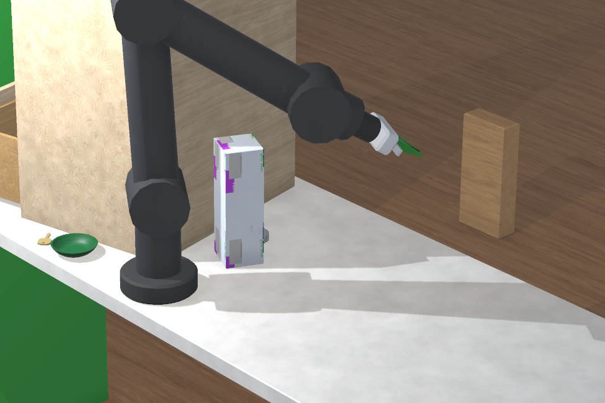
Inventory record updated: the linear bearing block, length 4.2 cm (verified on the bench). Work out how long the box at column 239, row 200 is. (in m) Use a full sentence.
The true length of the box at column 239, row 200, not its pixel size, is 0.22 m.
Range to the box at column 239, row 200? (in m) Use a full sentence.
The box at column 239, row 200 has a depth from the camera of 3.41 m.
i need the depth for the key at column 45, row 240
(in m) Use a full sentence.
The distance from the camera to the key at column 45, row 240 is 3.53 m.
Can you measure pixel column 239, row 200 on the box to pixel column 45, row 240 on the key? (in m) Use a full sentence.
A string stretched from pixel column 239, row 200 on the box to pixel column 45, row 240 on the key would measure 0.37 m.
